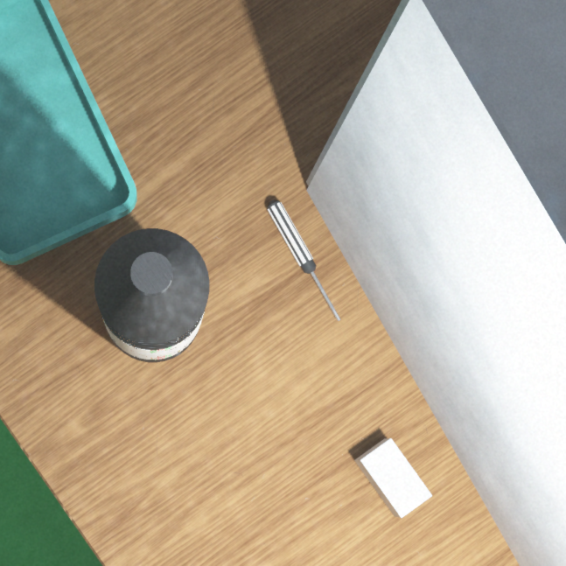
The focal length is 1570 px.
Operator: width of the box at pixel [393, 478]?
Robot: 0.037 meters
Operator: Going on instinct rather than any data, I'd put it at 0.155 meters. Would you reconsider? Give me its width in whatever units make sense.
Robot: 0.037 meters
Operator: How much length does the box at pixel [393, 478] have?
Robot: 0.063 meters
